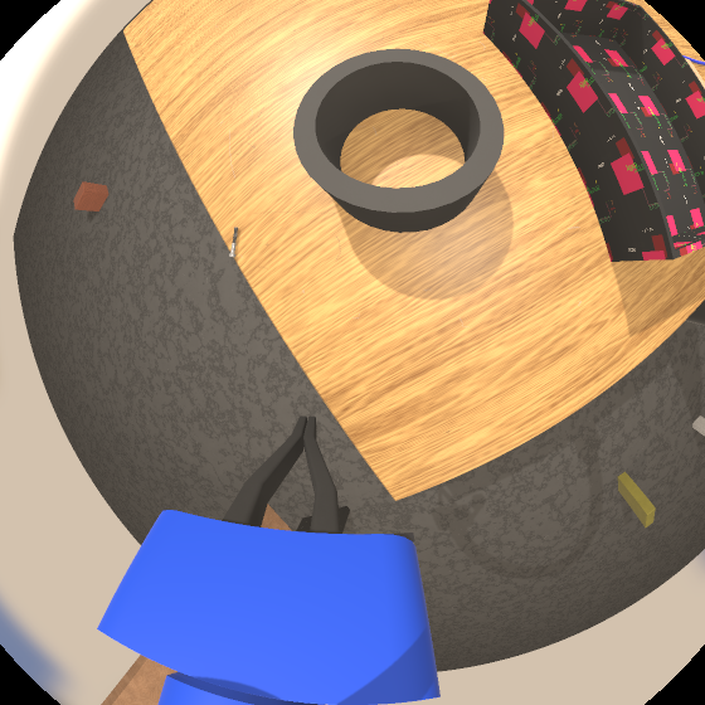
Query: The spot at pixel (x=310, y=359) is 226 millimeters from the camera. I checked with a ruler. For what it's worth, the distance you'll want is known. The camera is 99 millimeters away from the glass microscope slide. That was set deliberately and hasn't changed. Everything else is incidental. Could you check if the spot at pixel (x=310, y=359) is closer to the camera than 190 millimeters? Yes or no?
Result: no
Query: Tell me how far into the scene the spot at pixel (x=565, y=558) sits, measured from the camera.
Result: 1445 millimeters
